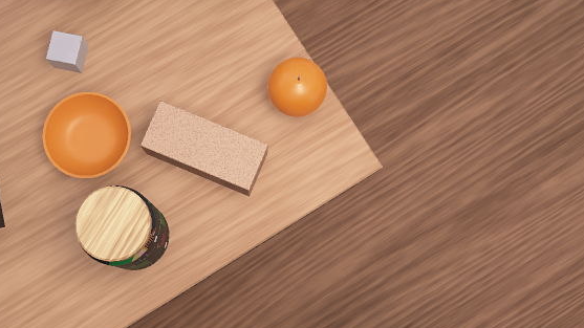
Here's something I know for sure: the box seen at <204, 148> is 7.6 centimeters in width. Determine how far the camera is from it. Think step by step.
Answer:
Real size ≈ 7.6 cm (as stated)
Endpoints: (193, 173), (214, 123)
Size in pixels = √((214 − 193)² + (173 − 123)²) = 54 px
Focal length ≈ 770 px
Distance = focal length × real size ÷ size in pixels = 770 × 7.6 ÷ 54 = 108.4 cm
